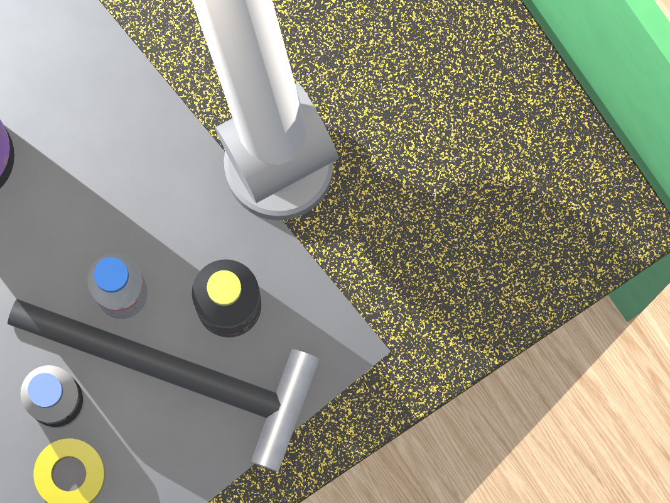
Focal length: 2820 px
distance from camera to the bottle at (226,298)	2.48 meters
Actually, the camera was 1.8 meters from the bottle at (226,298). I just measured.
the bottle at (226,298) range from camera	1.8 meters
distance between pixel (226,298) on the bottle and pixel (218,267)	0.03 meters
